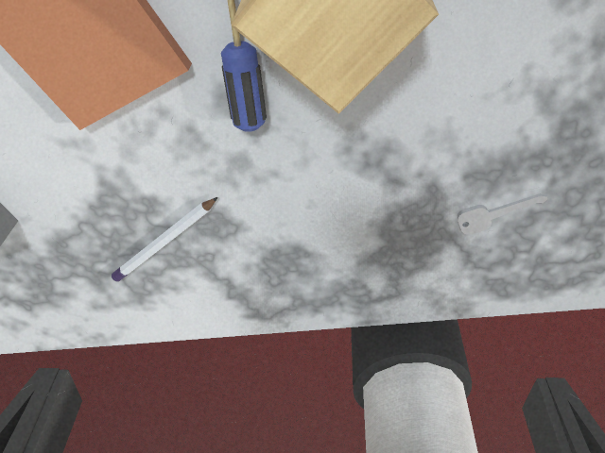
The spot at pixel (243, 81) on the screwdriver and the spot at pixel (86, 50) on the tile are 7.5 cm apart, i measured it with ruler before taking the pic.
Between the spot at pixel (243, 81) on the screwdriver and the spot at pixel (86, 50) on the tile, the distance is 7.5 cm.
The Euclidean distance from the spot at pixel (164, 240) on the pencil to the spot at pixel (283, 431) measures 186.9 cm.
